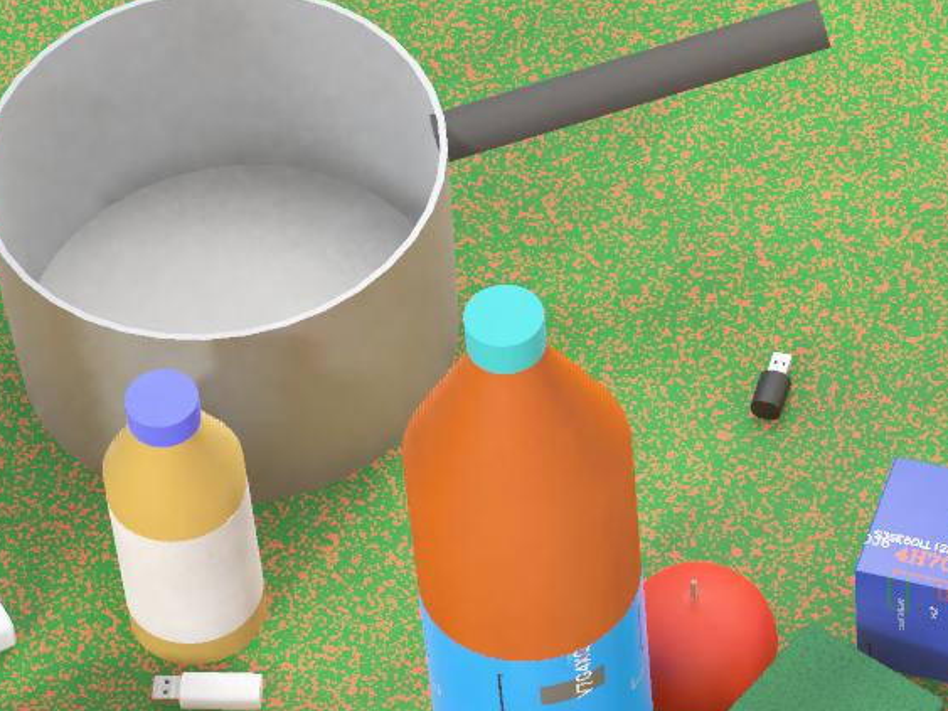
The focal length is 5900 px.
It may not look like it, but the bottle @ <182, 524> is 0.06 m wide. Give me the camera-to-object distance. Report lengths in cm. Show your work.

True size = 6.0 cm (your figure)
Edge pixels: (113, 528), (249, 505)
Apparent size = √((249 - 113)² + (528 - 505)²) = 138 px
Depth = focal length × true size / apparent size = 5900 × 6.0 / 138 = 256.5 cm
